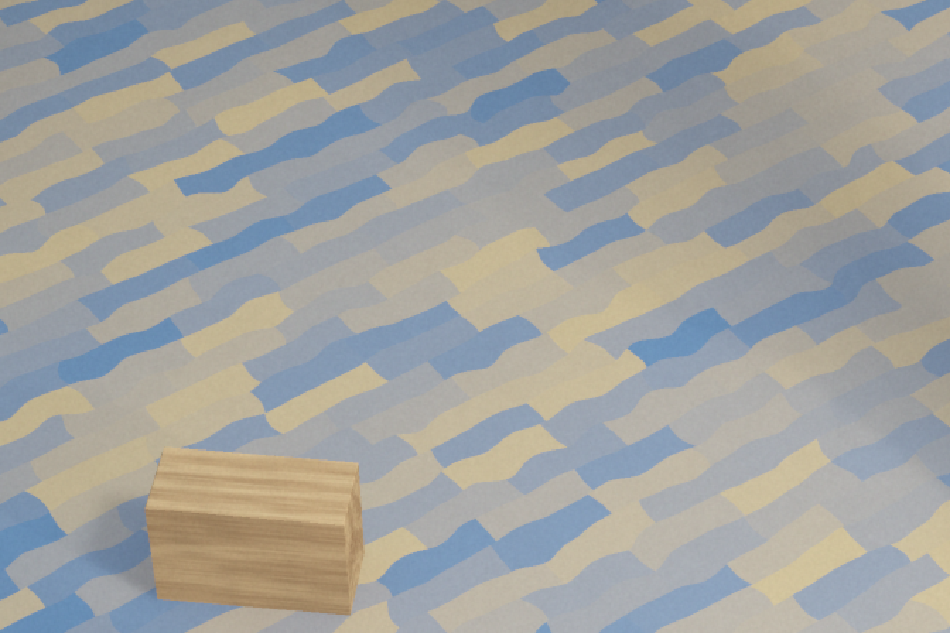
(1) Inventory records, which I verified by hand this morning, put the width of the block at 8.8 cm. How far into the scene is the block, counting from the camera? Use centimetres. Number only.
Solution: 114.1
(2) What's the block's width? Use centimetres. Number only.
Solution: 8.8
